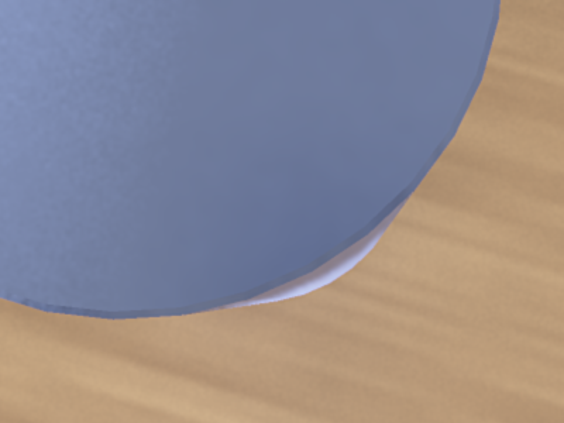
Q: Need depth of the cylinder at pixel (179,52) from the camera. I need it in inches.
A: 1.9 in
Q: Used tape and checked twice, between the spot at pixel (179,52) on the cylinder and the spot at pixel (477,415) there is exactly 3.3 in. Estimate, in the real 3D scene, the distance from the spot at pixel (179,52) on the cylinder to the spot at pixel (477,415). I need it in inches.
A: 3.3 in
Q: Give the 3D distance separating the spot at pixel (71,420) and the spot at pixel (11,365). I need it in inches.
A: 0.5 in
